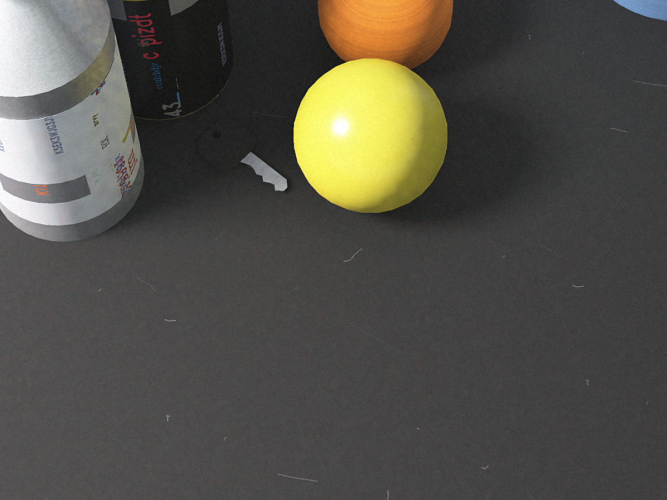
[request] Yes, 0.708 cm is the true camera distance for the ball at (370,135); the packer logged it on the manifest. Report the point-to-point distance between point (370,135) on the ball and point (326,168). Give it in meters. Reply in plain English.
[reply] Somewhere around 0.025 m.
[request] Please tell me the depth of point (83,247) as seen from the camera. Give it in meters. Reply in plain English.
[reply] 0.756 m.
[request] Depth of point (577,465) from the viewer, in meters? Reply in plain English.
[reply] 0.704 m, roughly.
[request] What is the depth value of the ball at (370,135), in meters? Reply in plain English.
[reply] 0.708 cm can't be right. It looks like about 0.708 m.
